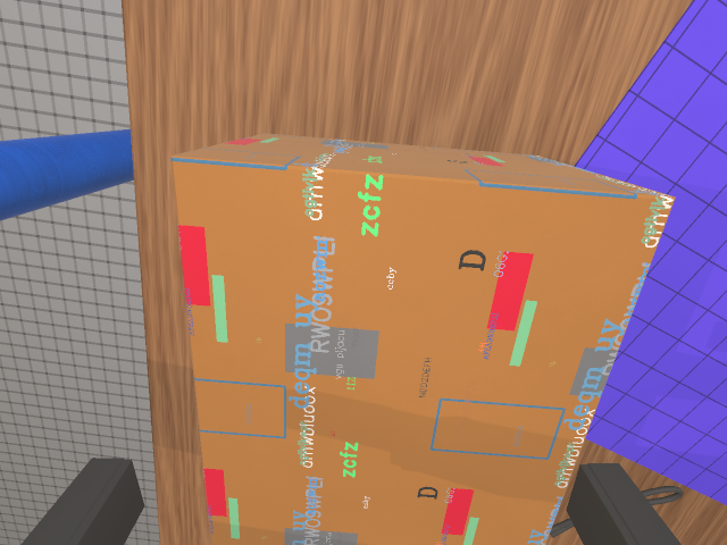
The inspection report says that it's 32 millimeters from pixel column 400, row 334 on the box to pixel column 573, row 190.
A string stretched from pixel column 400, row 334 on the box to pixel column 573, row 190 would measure 32 millimeters.
